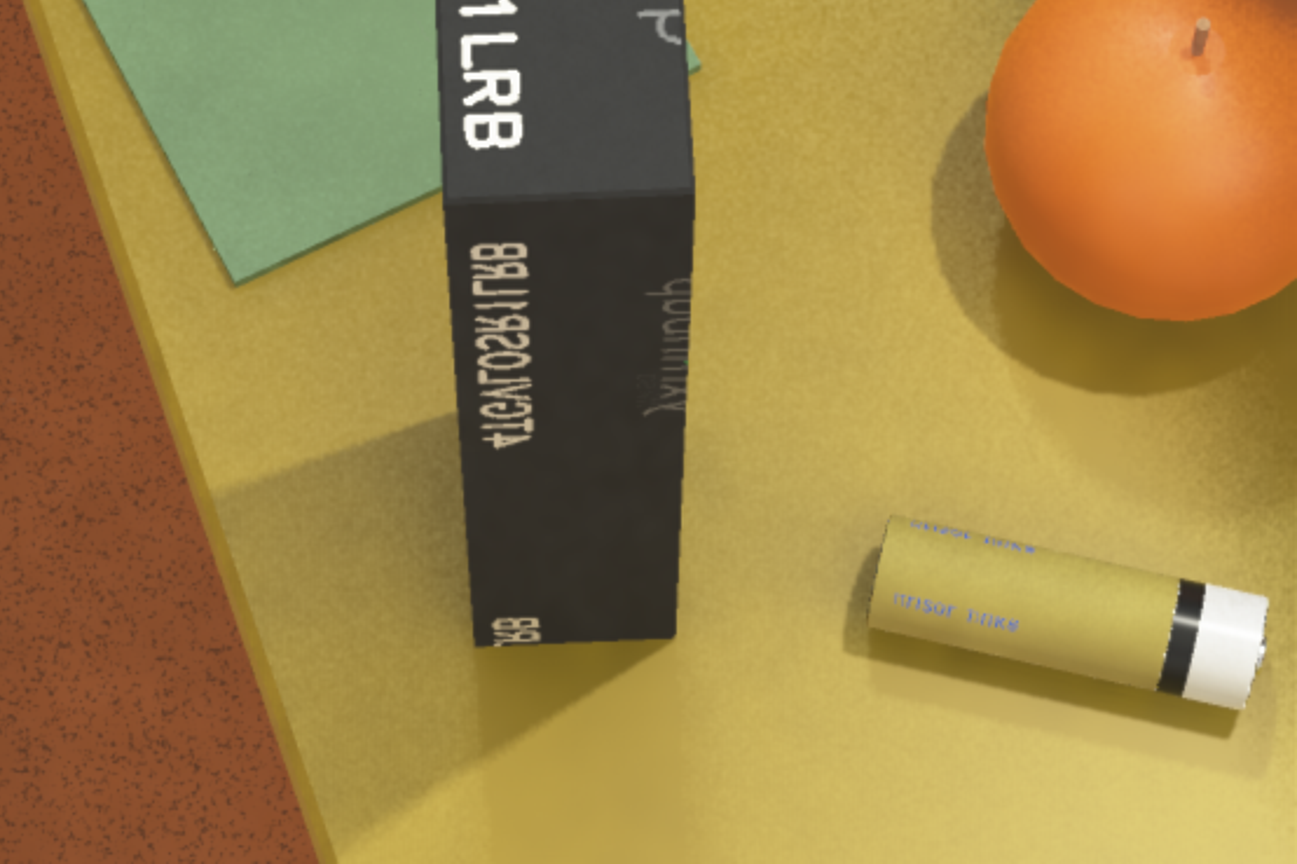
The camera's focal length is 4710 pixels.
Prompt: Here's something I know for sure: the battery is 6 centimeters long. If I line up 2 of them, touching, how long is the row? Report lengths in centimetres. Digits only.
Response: 12

